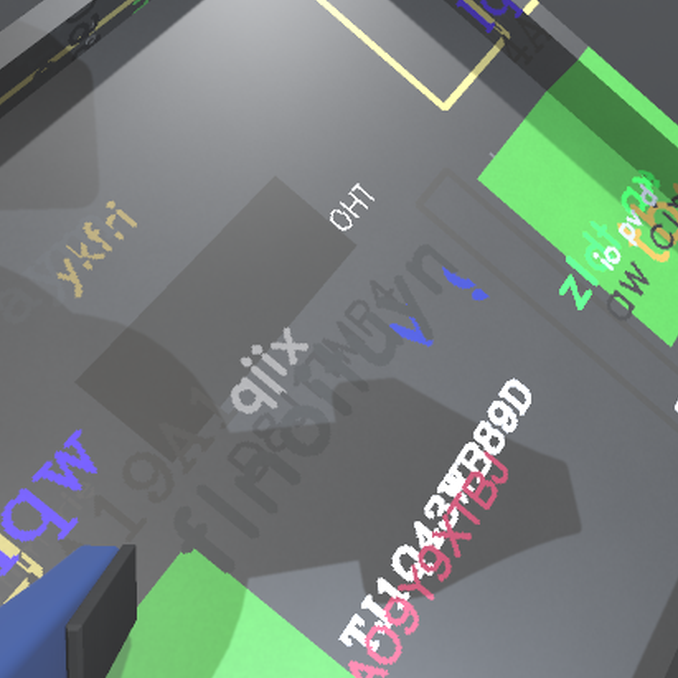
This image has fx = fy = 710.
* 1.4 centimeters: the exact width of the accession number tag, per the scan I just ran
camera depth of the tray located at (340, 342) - 12.8 centimeters
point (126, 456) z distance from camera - 11.4 centimeters
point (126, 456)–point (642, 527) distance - 9.5 centimeters
